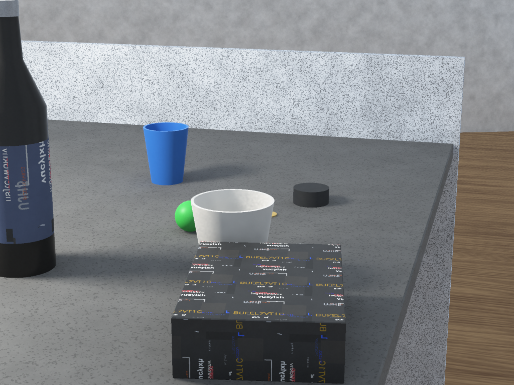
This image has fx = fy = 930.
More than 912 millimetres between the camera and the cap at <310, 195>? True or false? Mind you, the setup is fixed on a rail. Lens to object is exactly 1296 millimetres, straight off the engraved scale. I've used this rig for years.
True.
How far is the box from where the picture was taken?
Depth: 799 millimetres.
